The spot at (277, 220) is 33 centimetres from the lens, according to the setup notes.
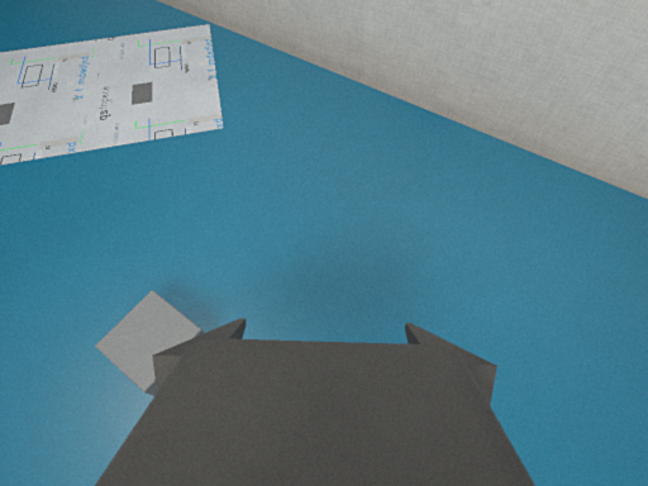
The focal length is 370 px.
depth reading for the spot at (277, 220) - 33 centimetres.
